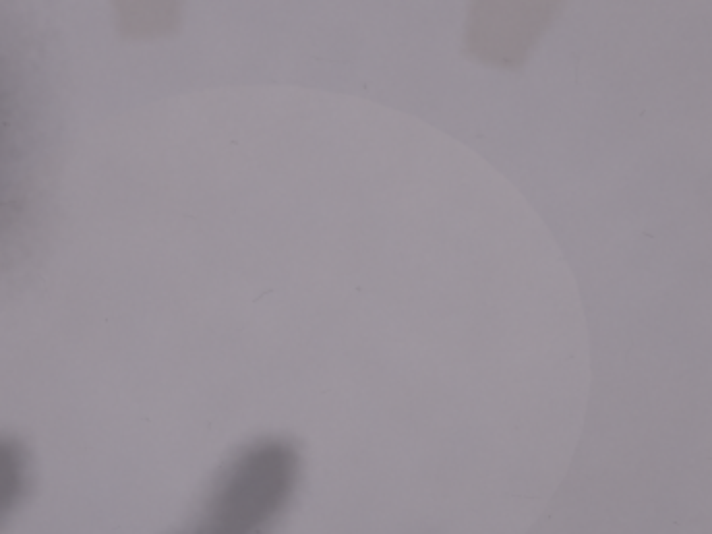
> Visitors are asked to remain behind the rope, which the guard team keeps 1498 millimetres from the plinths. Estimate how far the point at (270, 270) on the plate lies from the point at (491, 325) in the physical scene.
38 millimetres
